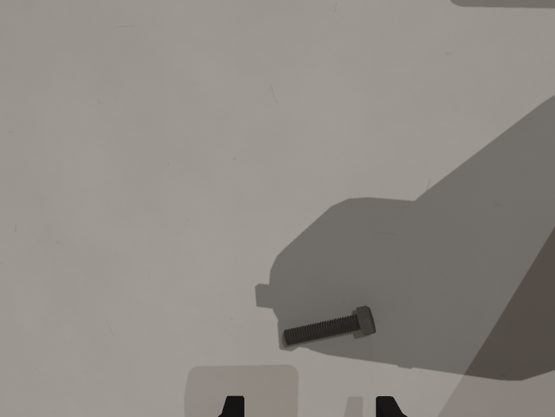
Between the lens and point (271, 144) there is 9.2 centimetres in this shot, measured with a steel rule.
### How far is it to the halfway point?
4.6 centimetres

